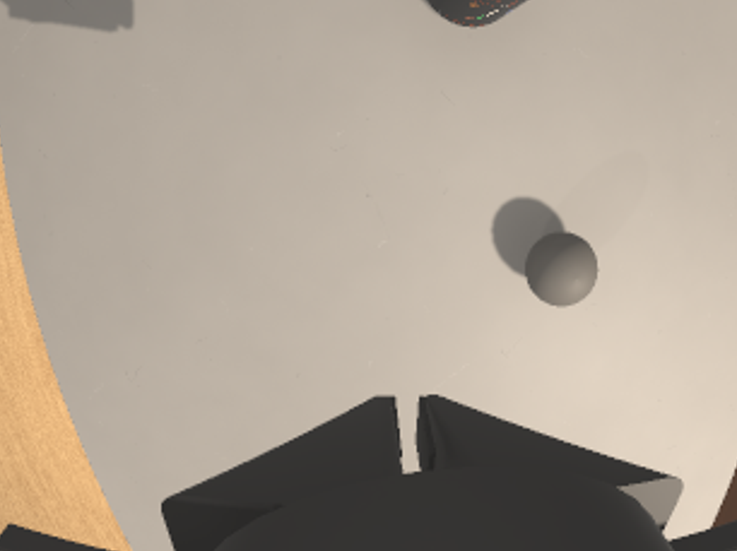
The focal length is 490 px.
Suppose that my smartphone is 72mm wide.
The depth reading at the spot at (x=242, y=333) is 294mm.
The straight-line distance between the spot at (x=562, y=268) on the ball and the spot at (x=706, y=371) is 197mm.
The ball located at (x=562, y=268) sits 243mm from the camera.
